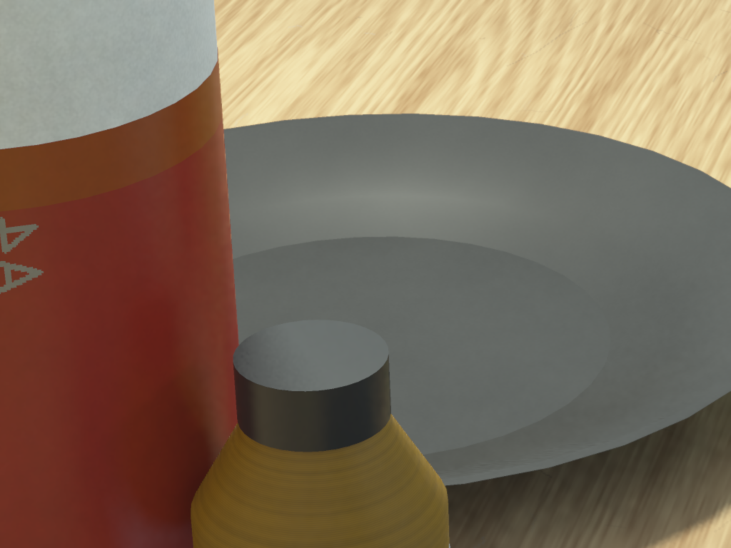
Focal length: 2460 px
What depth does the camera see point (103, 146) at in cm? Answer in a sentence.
Its depth is about 45.5 cm.
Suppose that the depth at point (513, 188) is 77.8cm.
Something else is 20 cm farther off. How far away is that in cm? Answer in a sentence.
Going by the figure you gave, it's 97.8 cm.
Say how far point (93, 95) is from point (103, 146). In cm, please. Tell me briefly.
1 cm
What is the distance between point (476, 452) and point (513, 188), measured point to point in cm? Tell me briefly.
Straight line: 15.9 cm.
